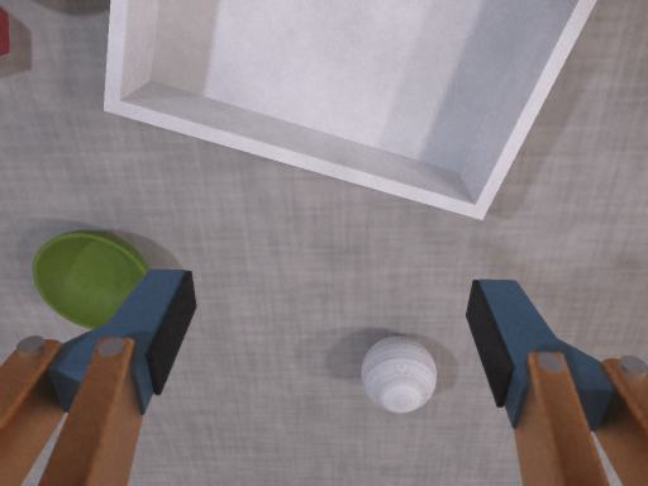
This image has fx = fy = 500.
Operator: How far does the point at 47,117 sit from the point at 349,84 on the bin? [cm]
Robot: 19.4
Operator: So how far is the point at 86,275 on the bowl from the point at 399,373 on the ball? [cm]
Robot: 24.3
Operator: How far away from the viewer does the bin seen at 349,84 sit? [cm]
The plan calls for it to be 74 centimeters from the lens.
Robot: 29.7
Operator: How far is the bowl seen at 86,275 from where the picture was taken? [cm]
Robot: 37.5
